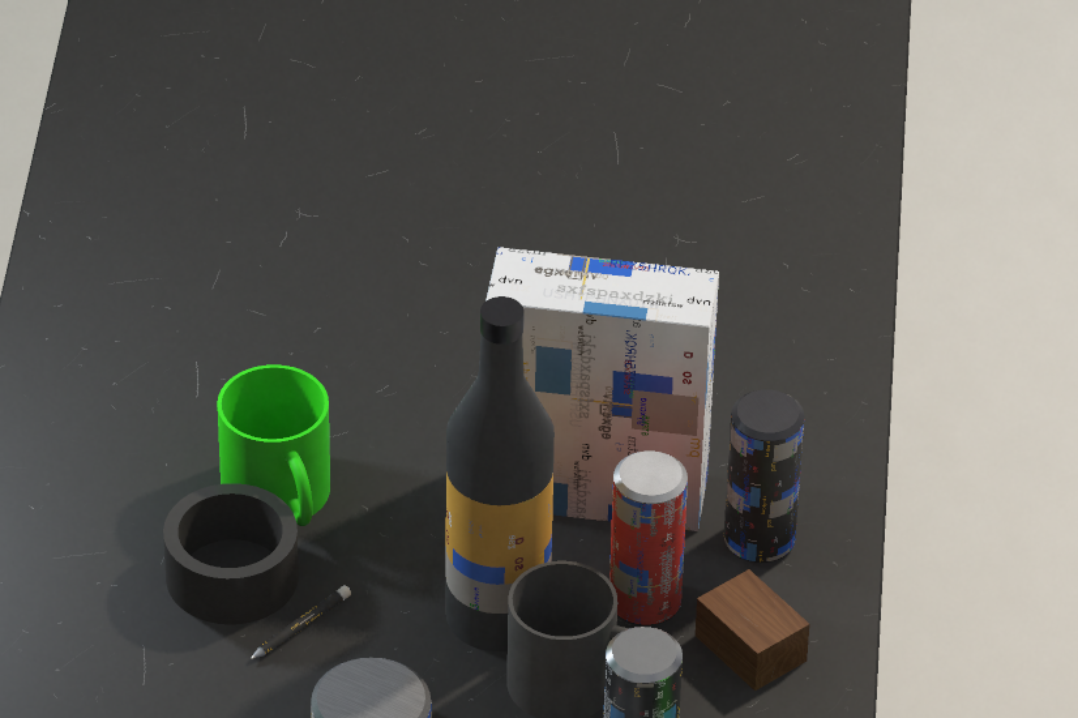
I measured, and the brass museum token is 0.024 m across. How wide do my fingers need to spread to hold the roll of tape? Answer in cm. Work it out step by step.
Distance from the camera: about 366.7 cm
Edge pixels: (165, 555), (297, 551)
Size in the image = sqrt((297 - 165)^2 + (555 - 551)^2) = 132 px
Focal length: about 5070 px
Physical size = distance from the camera * size in the image / focal length = 366.7 * 132 / 5070 = 9.5 cm
